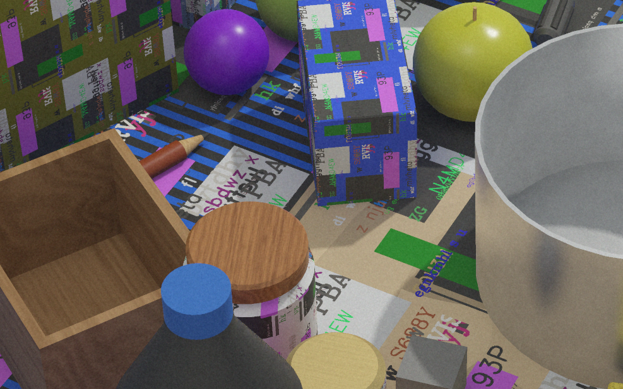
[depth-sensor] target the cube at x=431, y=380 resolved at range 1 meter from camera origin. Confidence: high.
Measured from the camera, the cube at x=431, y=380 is 1 meter away.
